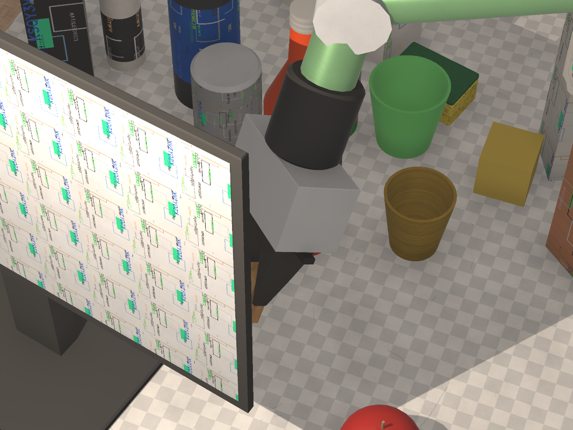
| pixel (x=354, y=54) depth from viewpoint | 98.3 cm. |
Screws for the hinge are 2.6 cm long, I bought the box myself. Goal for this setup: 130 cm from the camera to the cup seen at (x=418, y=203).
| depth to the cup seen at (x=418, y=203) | 131.3 cm. |
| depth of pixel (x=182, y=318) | 99.8 cm. |
